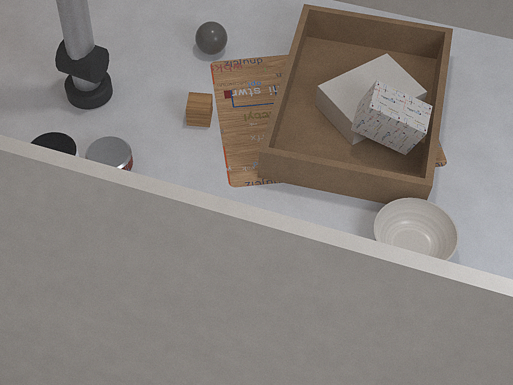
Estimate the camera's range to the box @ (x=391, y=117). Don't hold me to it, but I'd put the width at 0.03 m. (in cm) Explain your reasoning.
Actual size ≈ 13.4 cm
Edge pixels: (358, 102), (426, 133)
Apparent size = √((426 − 358)² + (133 − 102)²) = 75 px
Focal length ≈ 720 px
Depth = focal length × actual size / apparent size = 720 × 13.4 / 75 = 128.6 cm
